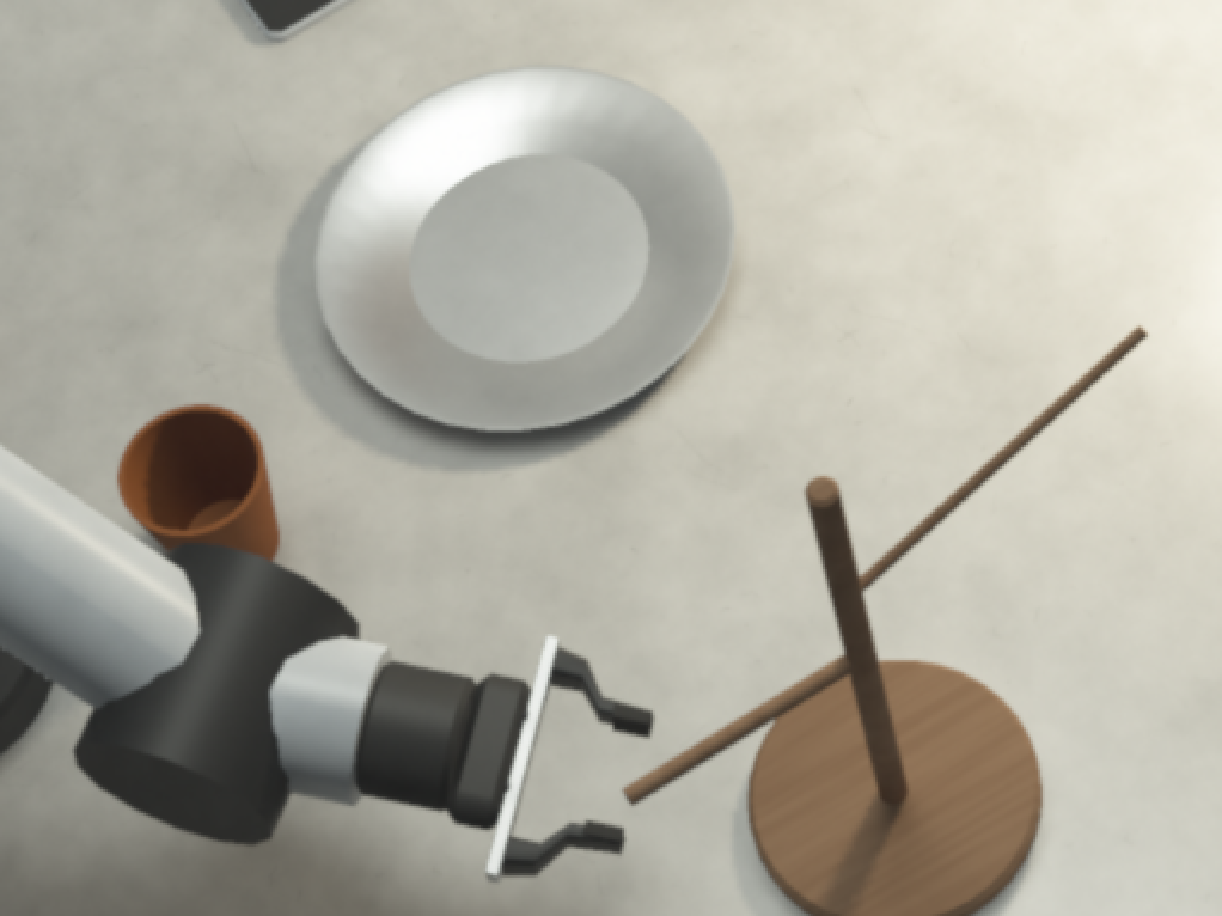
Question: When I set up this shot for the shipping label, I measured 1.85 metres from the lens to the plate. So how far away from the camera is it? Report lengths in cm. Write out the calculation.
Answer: Depth ≈ 185.0 cm (from the question)
Answer: 185.0 cm
